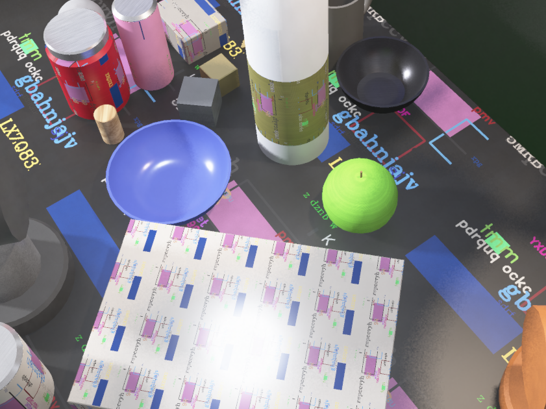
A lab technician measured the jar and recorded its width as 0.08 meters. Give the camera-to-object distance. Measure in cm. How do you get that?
True size = 8.0 cm, as given
Endpoints: (55, 73), (118, 52)
Size in pixels = √((118 - 55)² + (73 - 52)²) = 66 px
Focal length ≈ 810 px
Distance from the camera = focal length · true size / size in pixels = 810 · 8.0 / 66 = 98.2 cm
